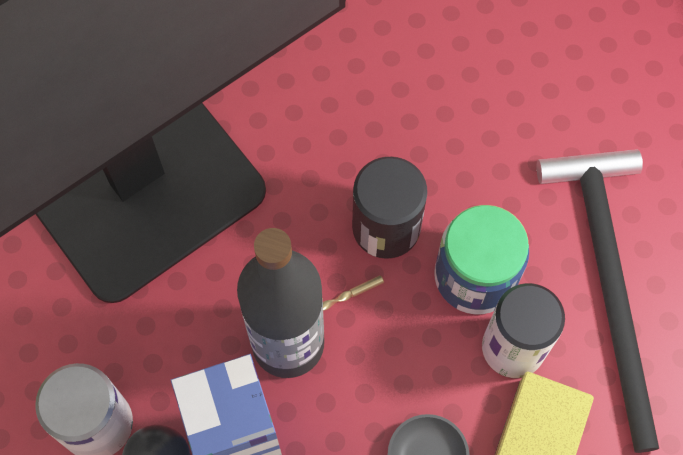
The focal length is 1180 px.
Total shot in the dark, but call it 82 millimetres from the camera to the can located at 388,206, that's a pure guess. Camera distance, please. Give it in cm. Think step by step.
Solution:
Physical size ≈ 7.1 cm
Edge pixels: (353, 206), (424, 208)
Apparent size = √((424 - 353)² + (208 - 206)²) = 71 px
Distance from the camera = focal length × physical size / apparent size = 1180 × 7.1 / 71 = 118.0 cm
